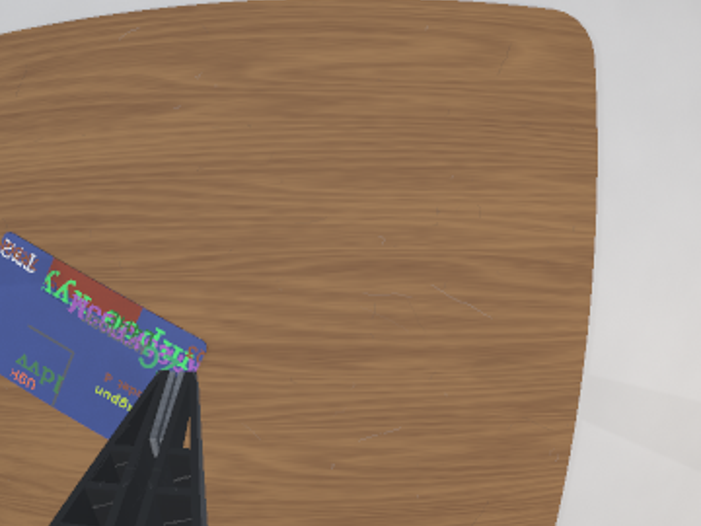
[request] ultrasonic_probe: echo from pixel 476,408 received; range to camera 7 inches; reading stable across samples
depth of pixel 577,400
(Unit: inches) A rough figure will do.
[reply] The depth is 7 inches.
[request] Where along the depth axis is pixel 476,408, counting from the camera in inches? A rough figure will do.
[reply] 7 inches from the camera.
